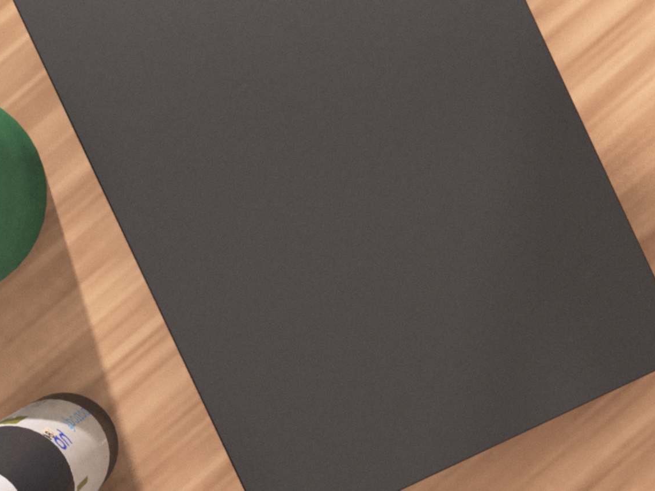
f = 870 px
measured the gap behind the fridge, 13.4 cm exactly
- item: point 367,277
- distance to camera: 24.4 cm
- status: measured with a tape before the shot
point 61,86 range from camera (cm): 24.3
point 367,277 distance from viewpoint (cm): 24.4
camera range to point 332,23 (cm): 24.3
